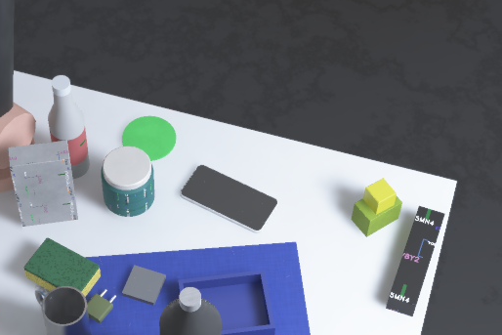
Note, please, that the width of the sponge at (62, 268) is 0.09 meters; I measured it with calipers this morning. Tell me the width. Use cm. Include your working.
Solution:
Actual span = 9.0 cm (as stated)
There's nothing to calculate: the width is 9.0 cm.
